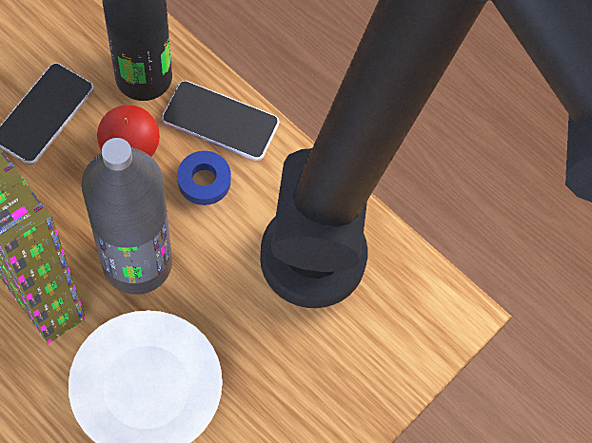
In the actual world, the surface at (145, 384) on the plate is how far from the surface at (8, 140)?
1.2 feet
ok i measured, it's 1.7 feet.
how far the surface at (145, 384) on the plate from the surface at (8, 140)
1.7 feet
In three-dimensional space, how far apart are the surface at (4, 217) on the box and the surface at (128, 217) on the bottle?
0.7 feet
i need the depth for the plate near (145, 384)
6.7 feet
